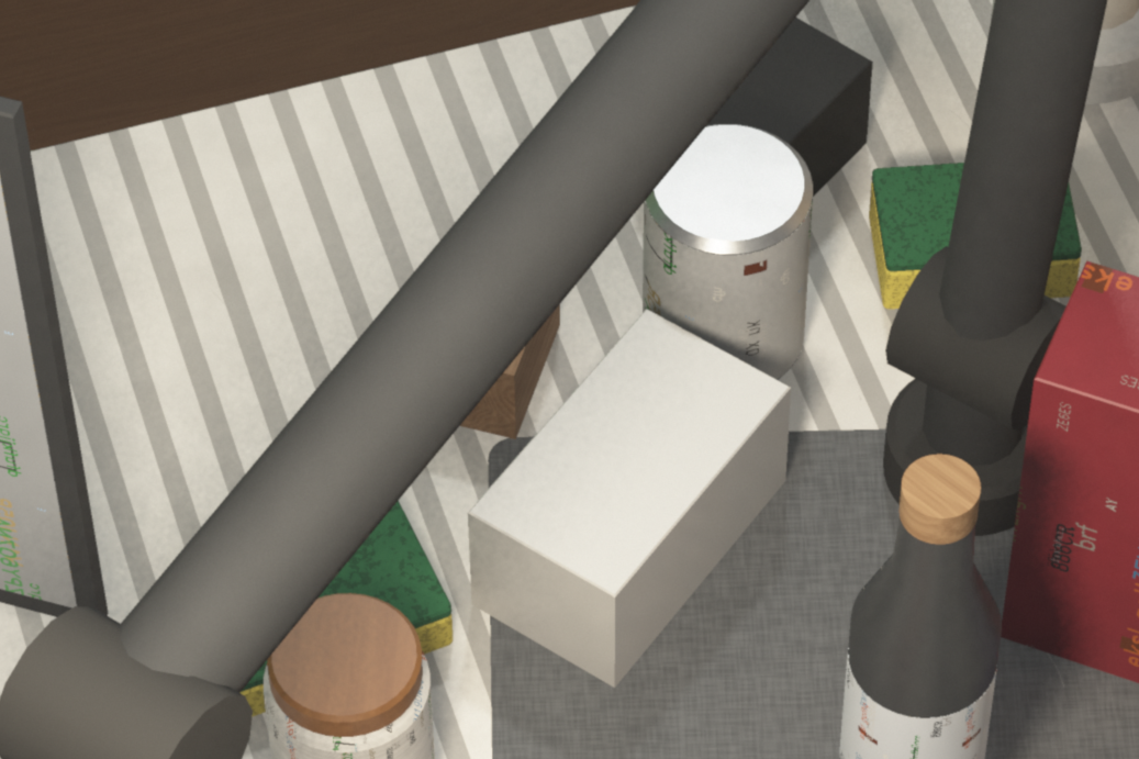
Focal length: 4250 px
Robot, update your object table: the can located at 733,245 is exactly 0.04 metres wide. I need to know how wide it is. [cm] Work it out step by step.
Physical size = 4.0 cm, as given
There's nothing to calculate: the width is 4.0 cm.
